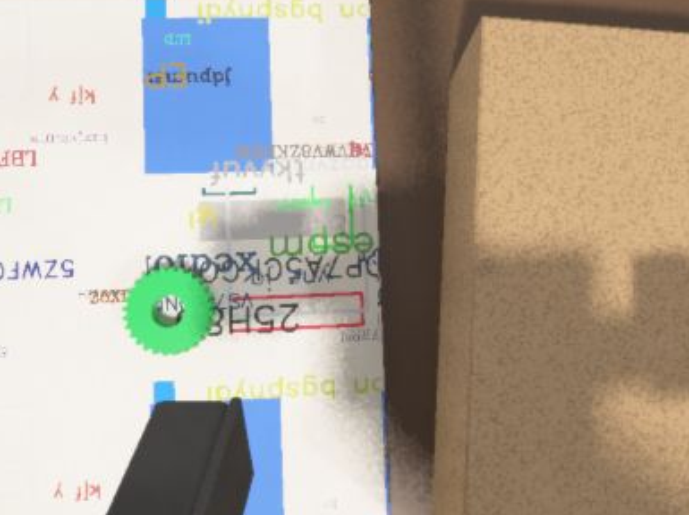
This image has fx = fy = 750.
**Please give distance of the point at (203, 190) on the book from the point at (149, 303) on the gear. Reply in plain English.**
The 3D distance between the point at (203, 190) on the book and the point at (149, 303) on the gear comes to 3.8cm.

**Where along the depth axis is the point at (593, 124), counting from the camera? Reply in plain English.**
The distance from the camera to the point at (593, 124) is 18.9cm.

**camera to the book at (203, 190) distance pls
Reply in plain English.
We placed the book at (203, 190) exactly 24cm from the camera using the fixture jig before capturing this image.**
Relative to the camera, the book at (203, 190) sits at a depth of 24cm.

